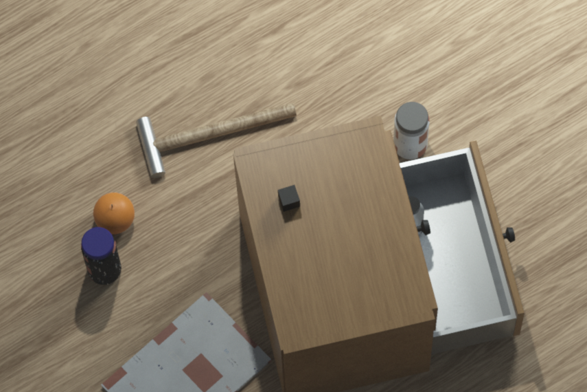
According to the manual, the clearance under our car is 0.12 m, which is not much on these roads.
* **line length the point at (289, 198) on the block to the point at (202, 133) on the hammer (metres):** 0.4
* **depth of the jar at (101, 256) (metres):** 4.6
